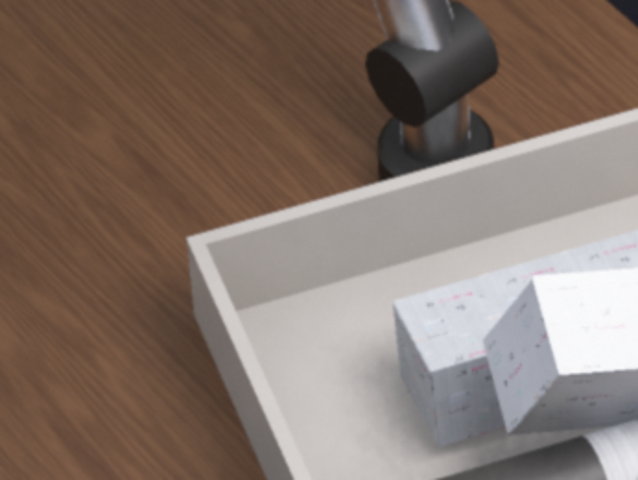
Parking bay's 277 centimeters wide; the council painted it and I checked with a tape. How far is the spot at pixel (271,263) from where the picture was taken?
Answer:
Approximately 314 centimeters
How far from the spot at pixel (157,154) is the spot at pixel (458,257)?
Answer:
Approximately 23 centimeters
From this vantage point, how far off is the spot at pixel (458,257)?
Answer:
Approximately 318 centimeters
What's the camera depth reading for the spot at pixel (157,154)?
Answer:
Approximately 326 centimeters
